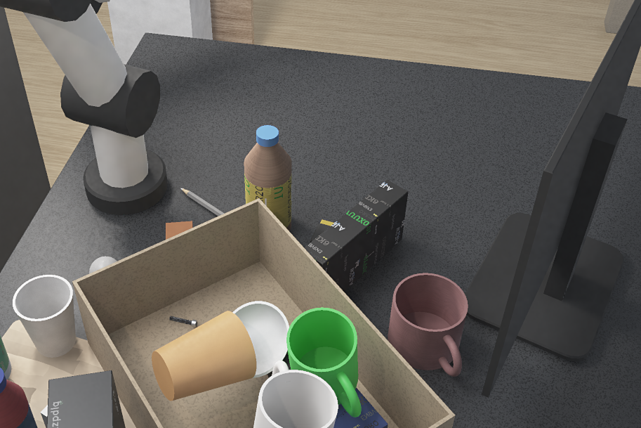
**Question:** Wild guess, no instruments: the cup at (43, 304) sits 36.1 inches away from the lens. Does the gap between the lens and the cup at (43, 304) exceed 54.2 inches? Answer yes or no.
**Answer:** no

